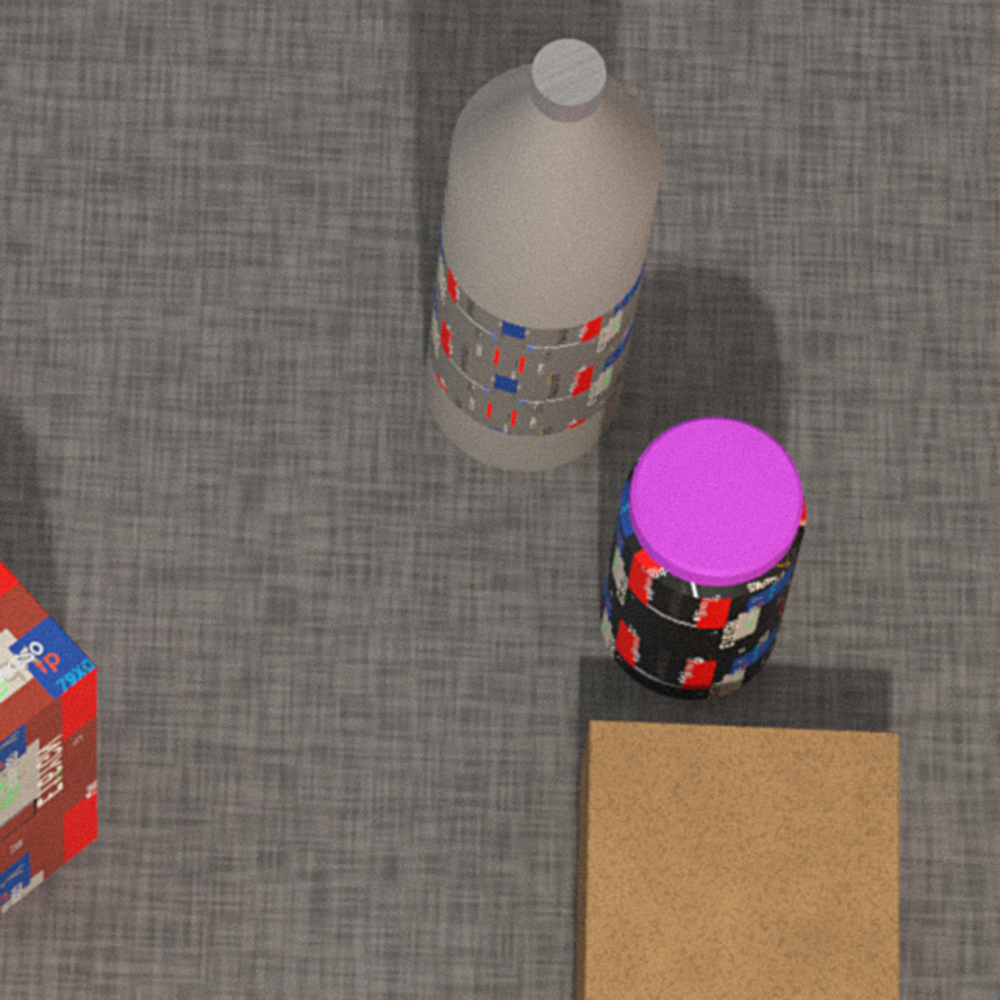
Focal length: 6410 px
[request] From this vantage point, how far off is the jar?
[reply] 2.69 m.
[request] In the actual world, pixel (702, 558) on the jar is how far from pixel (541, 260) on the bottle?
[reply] 0.15 m.
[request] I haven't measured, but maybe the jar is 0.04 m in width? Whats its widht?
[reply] 0.08 m.
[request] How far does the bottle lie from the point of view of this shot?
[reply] 2.65 m.
